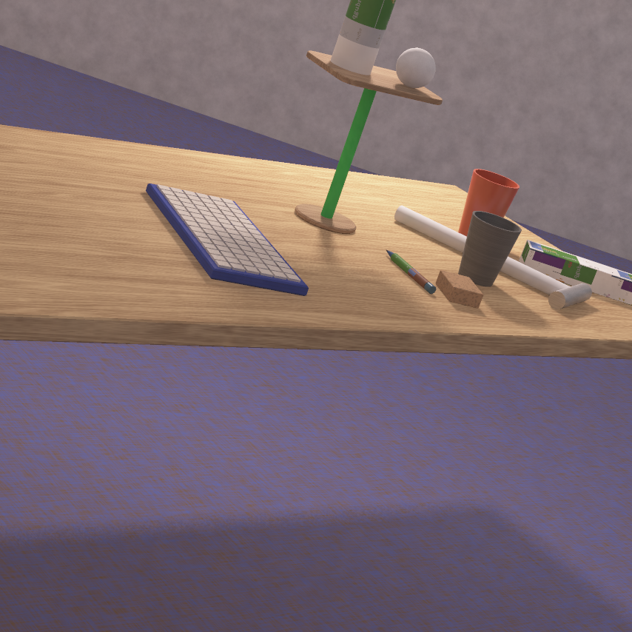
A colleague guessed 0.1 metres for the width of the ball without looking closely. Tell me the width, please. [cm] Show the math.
Distance ≈ 229.7 cm
Edge pixels: (396, 68), (435, 68)
Apparent size = 435 − 396 = 39 px
Focal length ≈ 1630 px
Actual size = distance × apparent size ÷ focal length = 229.7 × 39 ÷ 1630 = 5.5 cm
